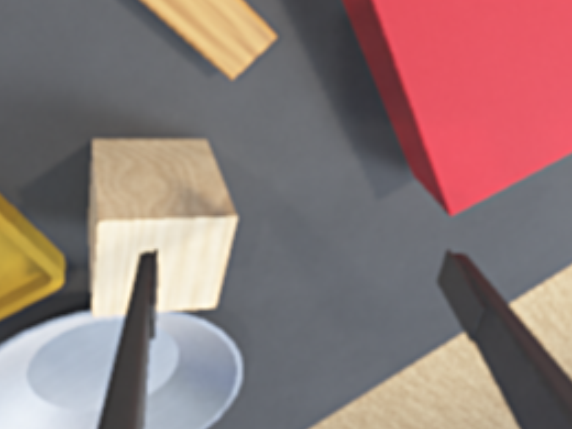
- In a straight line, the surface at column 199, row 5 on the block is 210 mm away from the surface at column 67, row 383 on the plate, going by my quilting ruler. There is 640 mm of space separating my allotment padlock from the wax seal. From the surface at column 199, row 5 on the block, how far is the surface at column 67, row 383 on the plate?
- 210 mm
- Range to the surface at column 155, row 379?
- Approximately 288 mm
